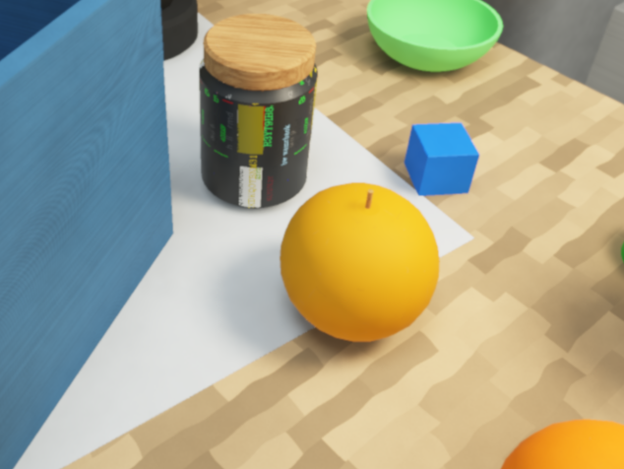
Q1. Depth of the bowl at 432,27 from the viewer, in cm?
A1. 60

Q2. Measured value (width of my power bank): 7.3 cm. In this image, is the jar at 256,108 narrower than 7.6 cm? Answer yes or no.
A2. Yes.

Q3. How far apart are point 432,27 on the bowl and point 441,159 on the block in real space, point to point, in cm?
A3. 21.1

